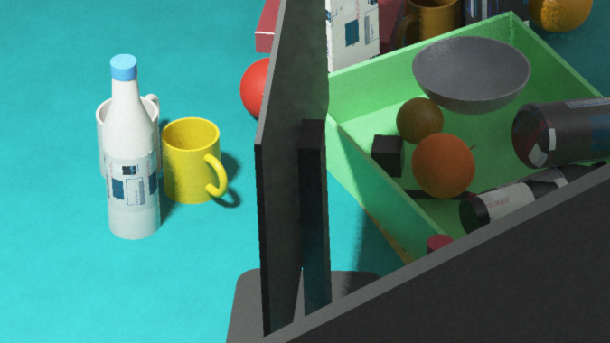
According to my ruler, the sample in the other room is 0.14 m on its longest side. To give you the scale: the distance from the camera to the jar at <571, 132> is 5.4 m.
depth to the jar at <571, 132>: 5.4 m
